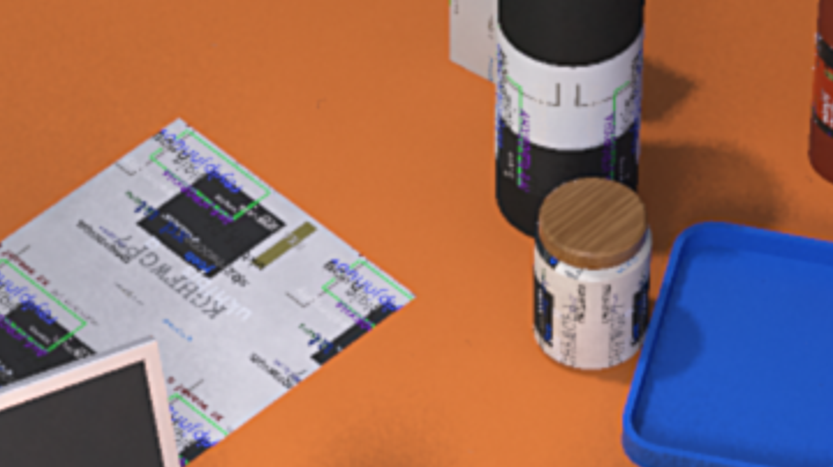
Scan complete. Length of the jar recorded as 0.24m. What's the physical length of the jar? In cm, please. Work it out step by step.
Actual span = 24.0 cm, as given
No estimate is needed, so the answer is 24.0 cm.
